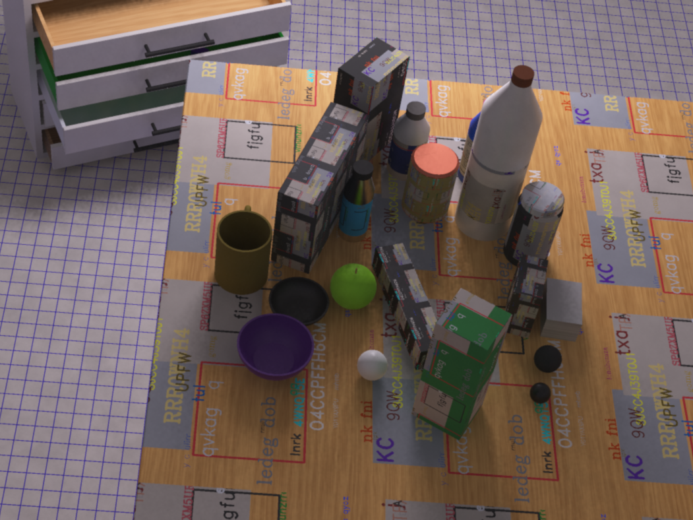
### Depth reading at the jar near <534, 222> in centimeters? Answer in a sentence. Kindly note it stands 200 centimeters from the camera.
The camera is 200 centimeters from the jar near <534, 222>.

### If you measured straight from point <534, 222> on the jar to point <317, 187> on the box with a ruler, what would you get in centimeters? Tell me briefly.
Straight line: 32 centimeters.

